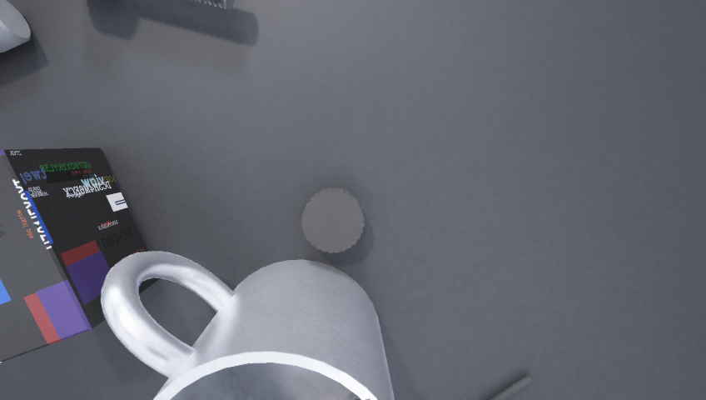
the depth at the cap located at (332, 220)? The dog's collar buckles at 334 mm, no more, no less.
167 mm
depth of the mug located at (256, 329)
115 mm
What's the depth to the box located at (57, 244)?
131 mm
